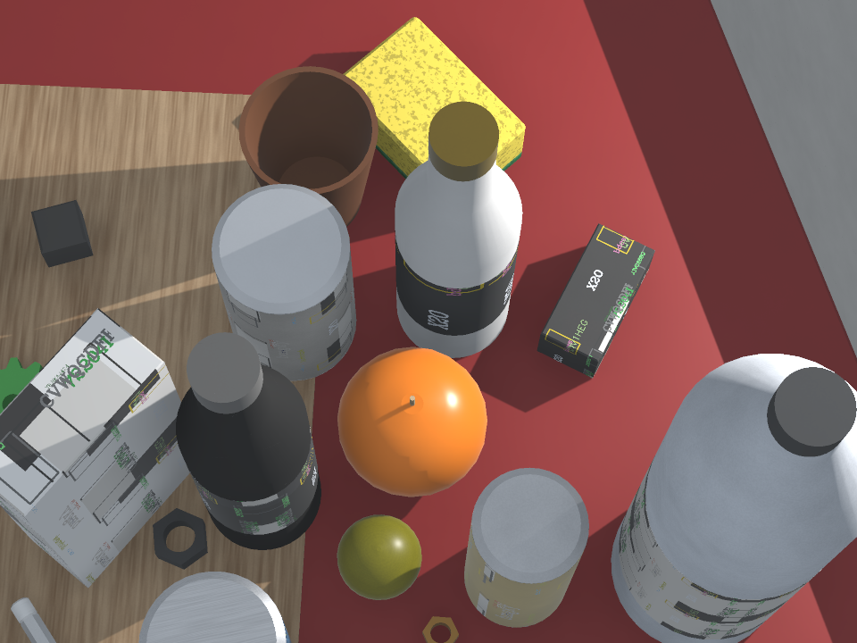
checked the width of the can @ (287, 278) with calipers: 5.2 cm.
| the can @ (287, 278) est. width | 5.2 cm. |
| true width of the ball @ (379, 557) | 3.4 cm. |
